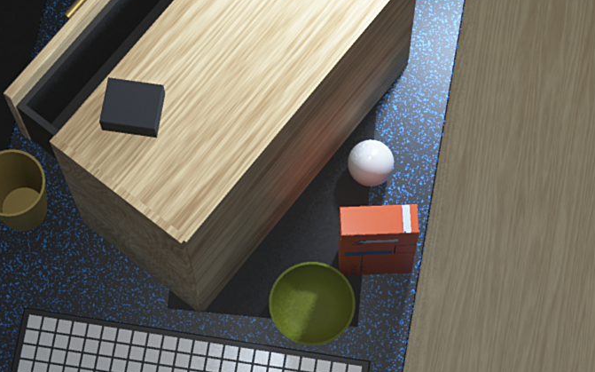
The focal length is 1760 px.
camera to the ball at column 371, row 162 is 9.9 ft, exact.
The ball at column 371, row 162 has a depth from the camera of 9.9 ft.
